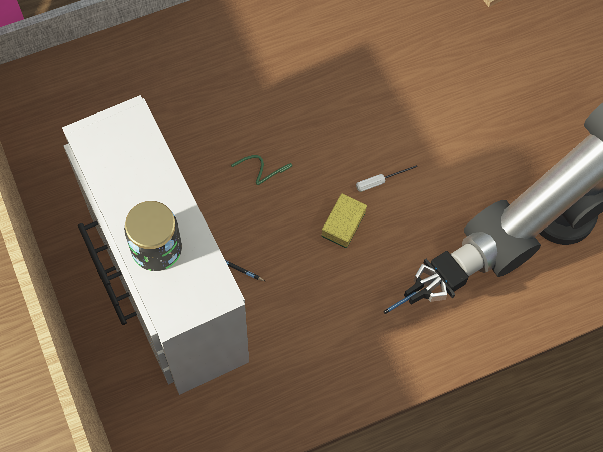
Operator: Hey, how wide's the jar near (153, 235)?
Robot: It's about 0.09m across.
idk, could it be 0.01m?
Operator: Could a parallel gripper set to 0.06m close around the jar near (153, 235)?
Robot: No.
